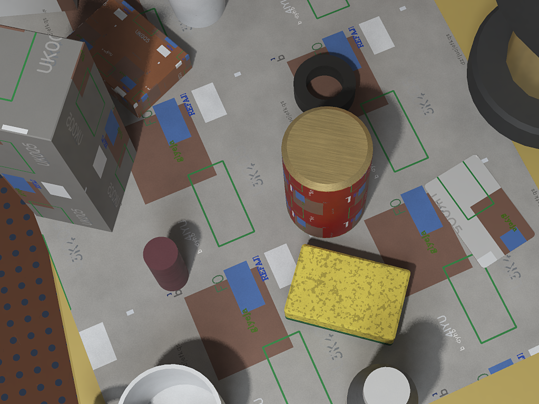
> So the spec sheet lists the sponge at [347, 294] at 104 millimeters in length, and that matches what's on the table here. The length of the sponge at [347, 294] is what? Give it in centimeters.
10.4 cm
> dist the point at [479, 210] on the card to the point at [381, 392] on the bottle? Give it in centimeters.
27.9 cm
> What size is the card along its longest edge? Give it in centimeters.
10 cm
